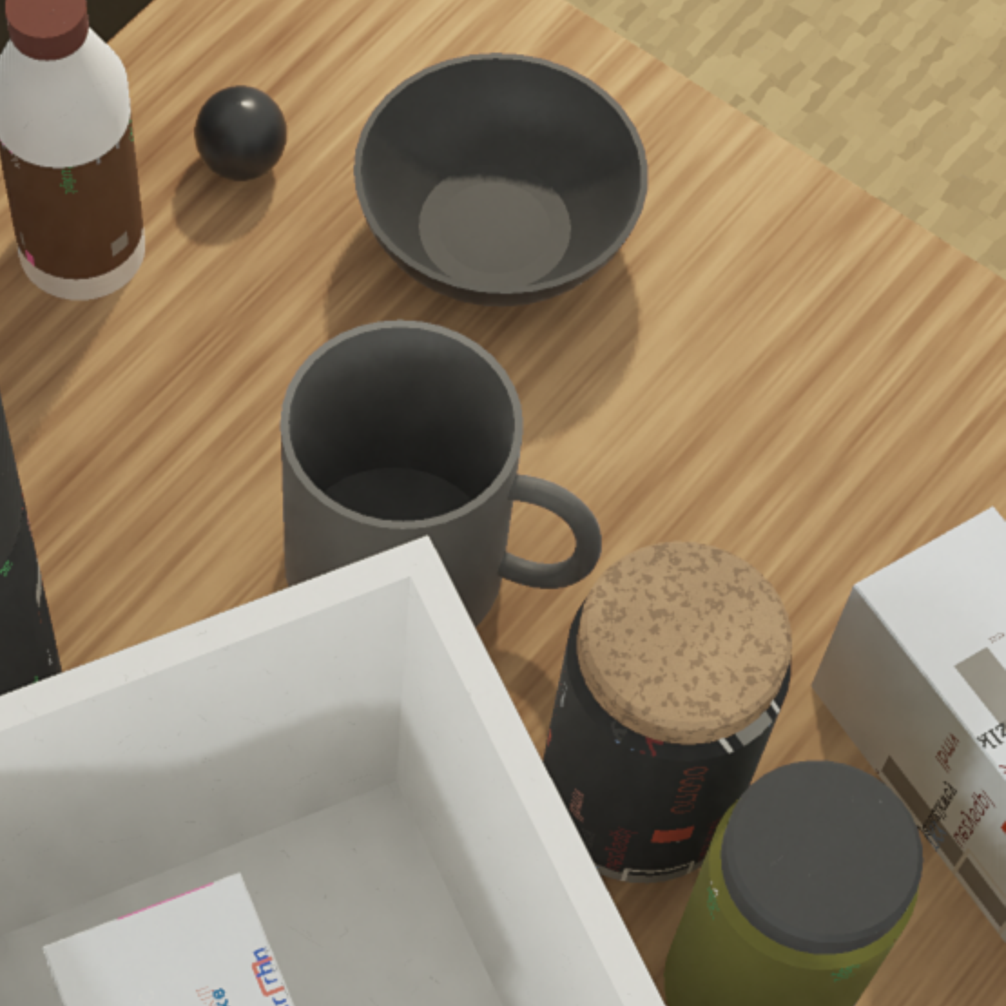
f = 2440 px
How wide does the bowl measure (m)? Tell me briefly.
The bowl: about 0.121 m.
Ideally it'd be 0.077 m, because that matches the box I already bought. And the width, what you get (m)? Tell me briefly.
0.121 m, roughly.
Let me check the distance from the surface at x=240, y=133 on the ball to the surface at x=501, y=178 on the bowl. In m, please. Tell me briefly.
The distance is about 0.116 m.
